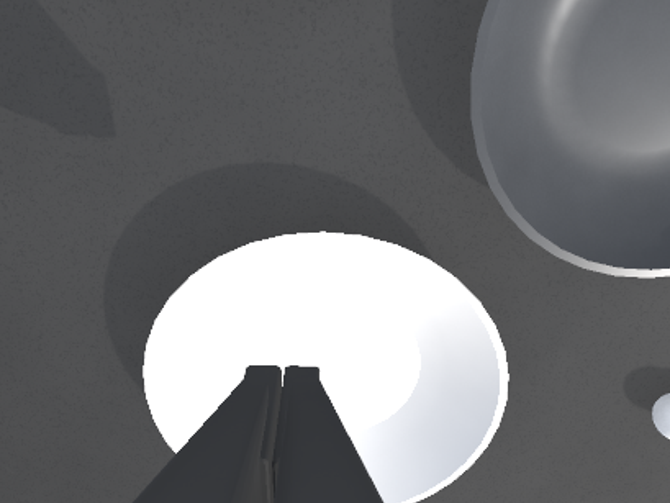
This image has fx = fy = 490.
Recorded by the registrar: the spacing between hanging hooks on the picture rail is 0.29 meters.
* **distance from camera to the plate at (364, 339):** 0.203 meters
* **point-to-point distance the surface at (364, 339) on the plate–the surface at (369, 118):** 0.088 meters
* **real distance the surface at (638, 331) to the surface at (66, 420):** 0.257 meters
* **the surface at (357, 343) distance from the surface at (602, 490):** 0.154 meters
